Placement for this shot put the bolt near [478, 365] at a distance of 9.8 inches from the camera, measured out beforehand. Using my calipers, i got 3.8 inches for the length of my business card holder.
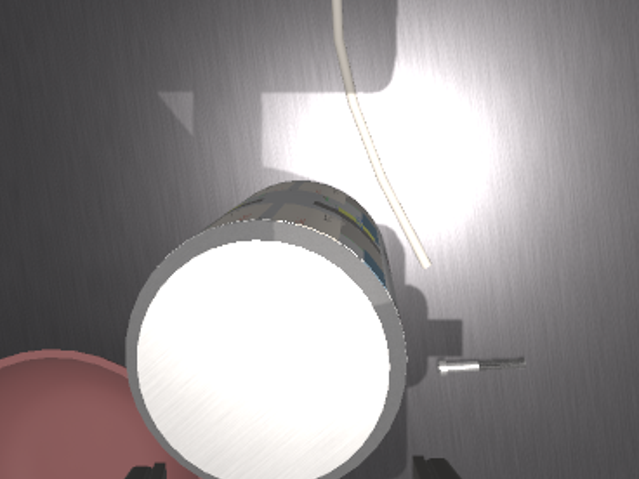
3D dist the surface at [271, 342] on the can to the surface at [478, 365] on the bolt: 4.8 inches
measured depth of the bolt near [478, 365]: 9.8 inches
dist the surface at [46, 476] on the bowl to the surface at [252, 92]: 6.1 inches
